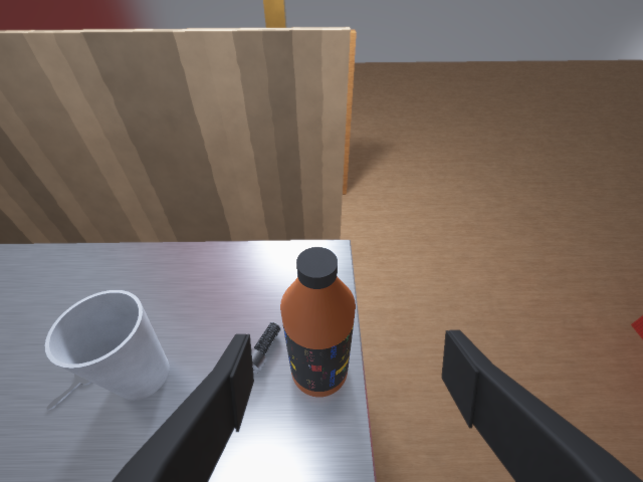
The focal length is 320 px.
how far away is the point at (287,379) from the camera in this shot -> ~34.2 cm
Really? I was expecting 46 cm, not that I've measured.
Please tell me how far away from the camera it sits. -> ~34.2 cm
